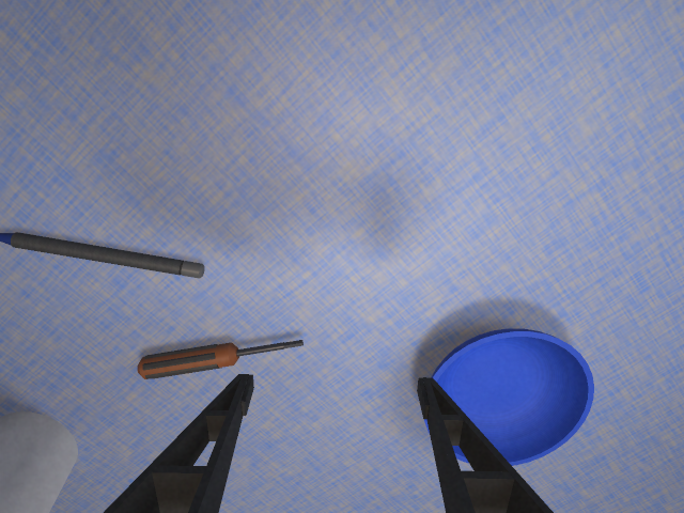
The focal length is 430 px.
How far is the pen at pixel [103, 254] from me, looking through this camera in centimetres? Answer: ~20.7 cm
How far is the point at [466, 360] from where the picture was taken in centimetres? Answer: ~23.6 cm
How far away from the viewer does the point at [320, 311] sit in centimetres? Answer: ~22.8 cm
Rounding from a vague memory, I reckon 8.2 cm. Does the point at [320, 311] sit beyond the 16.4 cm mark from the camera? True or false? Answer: true
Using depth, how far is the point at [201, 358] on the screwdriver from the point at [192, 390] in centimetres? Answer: ~3.5 cm
